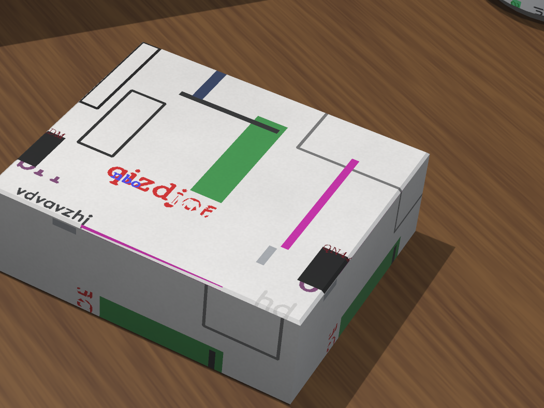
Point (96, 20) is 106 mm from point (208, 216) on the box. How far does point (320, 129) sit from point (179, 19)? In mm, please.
82 mm
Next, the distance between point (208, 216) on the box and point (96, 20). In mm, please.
106 mm
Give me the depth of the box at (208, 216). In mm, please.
324 mm
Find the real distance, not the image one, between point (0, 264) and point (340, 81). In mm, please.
106 mm
